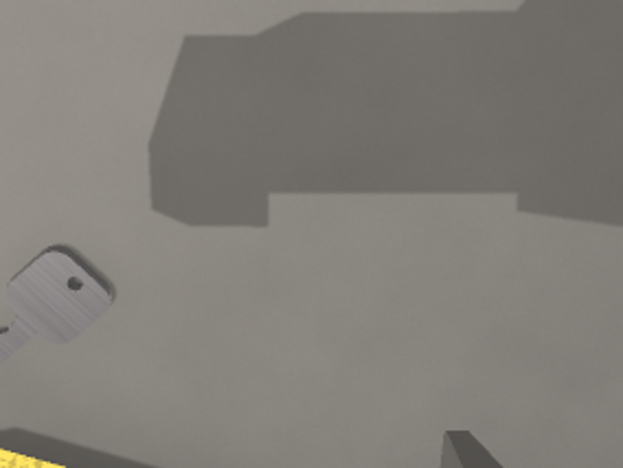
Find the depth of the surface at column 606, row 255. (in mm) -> 230 mm
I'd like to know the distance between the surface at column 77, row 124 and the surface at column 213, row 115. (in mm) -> 32 mm
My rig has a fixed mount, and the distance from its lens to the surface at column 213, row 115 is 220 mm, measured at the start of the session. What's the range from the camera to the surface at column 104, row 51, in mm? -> 210 mm
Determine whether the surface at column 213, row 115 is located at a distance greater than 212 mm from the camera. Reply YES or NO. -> YES
